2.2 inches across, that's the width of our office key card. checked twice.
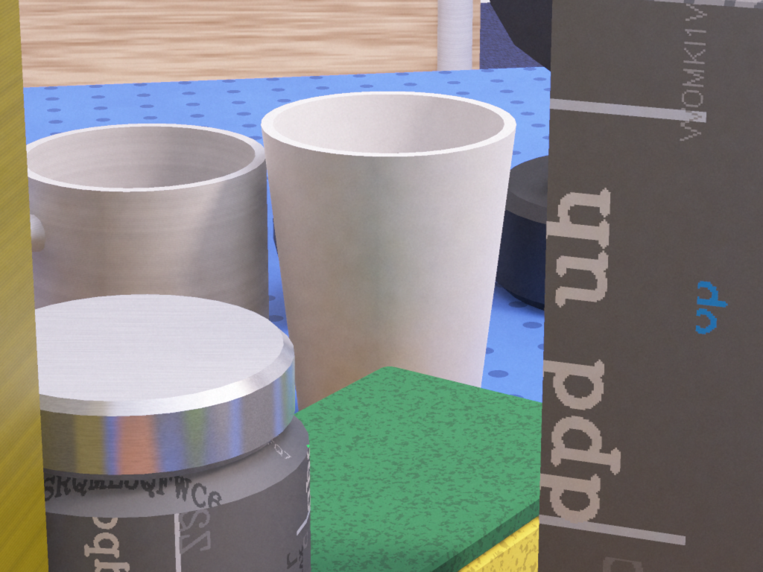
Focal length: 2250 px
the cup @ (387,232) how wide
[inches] The physical width of the cup @ (387,232) comes out to 2.3 inches.
